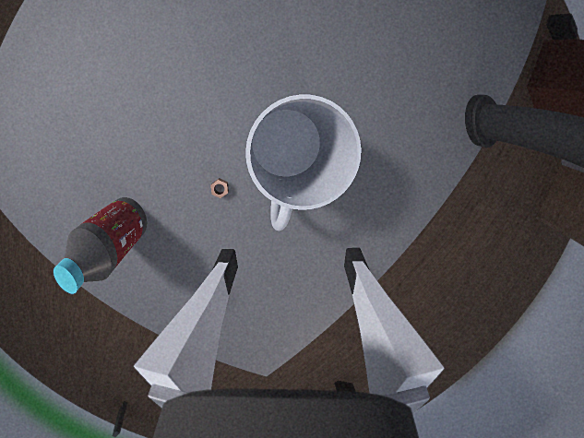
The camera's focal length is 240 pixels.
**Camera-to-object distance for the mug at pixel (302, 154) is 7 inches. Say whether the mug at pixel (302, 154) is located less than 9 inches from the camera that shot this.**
yes

